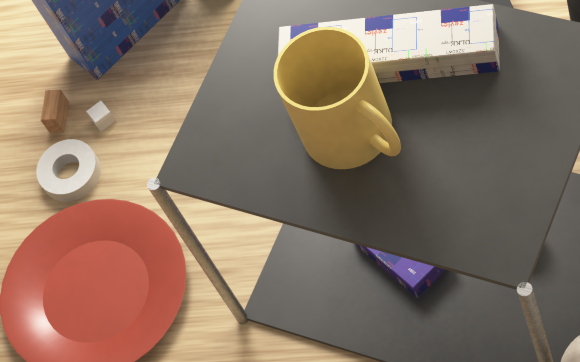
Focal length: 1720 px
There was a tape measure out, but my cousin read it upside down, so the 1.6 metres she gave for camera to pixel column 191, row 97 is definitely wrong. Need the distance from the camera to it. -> ~1.96 metres
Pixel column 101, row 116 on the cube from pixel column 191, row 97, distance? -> ~0.1 metres
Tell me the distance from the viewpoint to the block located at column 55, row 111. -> ~1.96 metres
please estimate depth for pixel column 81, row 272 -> ~1.88 metres
